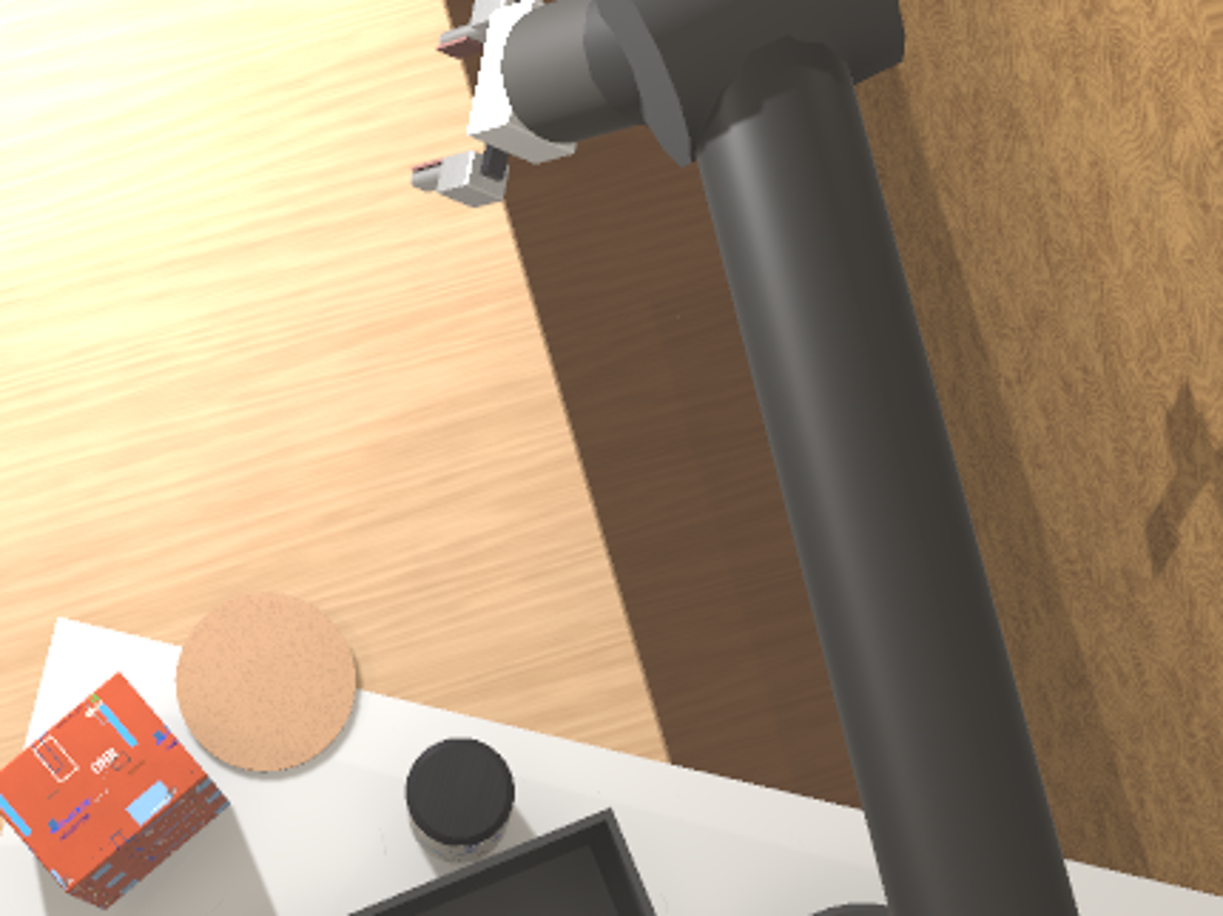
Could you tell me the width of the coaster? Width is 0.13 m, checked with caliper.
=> 0.13 m
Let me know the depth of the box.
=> 2.01 m
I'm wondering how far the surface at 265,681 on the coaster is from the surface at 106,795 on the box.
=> 0.27 m
